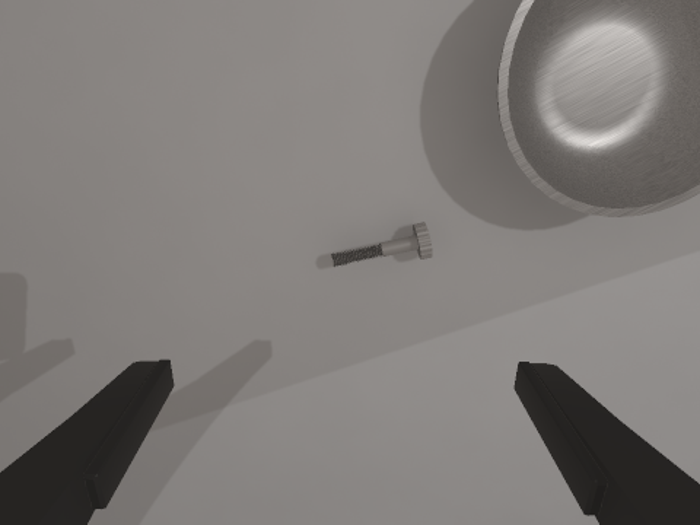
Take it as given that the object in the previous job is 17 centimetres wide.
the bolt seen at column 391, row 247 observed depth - 18 centimetres.
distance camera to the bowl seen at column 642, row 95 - 17 centimetres.
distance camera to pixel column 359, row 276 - 19 centimetres.
